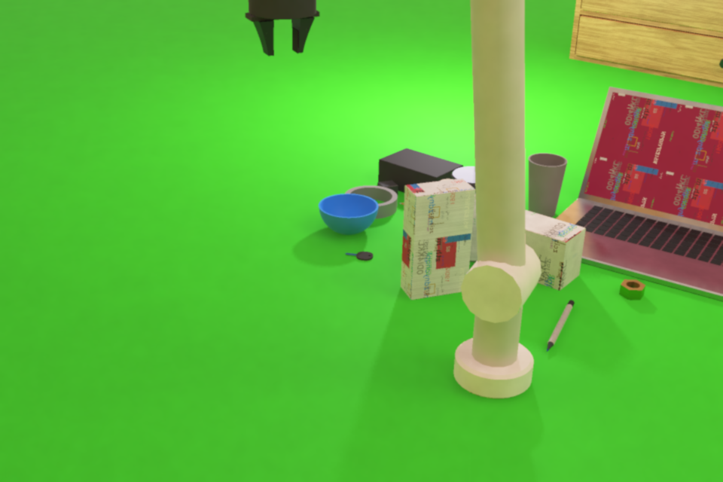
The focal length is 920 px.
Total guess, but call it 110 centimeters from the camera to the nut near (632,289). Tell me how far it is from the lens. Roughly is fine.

Approx. 135 centimeters.

